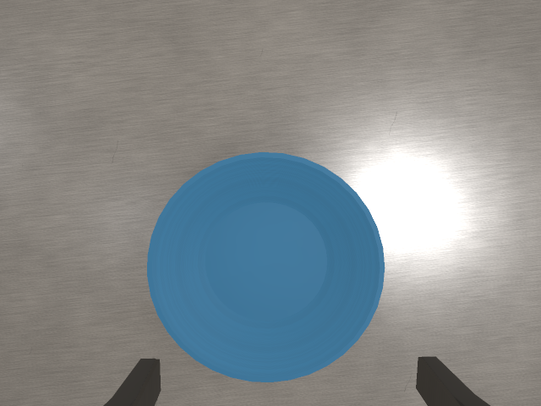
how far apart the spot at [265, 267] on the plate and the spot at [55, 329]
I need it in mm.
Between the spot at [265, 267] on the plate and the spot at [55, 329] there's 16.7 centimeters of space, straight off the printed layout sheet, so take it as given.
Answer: 167 mm
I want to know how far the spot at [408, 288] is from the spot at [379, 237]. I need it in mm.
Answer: 61 mm
